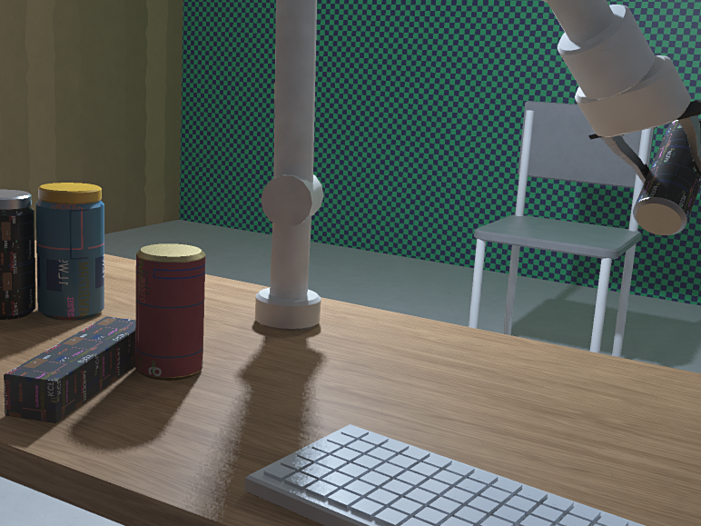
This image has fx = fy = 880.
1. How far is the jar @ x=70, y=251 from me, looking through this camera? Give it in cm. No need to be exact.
98 centimetres
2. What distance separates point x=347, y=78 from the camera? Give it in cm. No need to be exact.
448 centimetres
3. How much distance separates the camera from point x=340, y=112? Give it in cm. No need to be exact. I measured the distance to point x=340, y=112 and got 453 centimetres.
453 centimetres
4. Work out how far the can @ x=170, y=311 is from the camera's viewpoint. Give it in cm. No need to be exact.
82 centimetres
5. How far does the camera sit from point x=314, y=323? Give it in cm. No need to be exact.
103 centimetres
